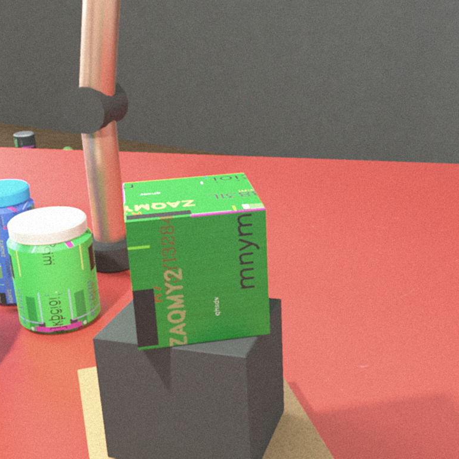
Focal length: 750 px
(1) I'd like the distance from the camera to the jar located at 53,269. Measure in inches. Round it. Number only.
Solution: 29
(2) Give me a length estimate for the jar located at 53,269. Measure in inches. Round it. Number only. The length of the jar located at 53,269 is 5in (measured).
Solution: 5
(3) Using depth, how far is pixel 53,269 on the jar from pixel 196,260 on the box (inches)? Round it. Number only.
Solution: 14
